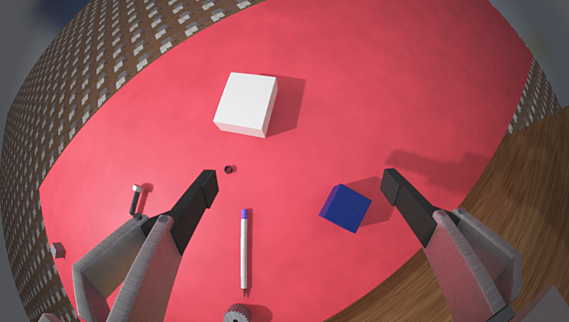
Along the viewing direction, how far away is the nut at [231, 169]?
roughly 9.8 inches
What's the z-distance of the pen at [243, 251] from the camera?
roughly 8.9 inches
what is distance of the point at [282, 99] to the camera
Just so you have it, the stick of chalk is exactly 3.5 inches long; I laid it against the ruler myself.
roughly 10.7 inches
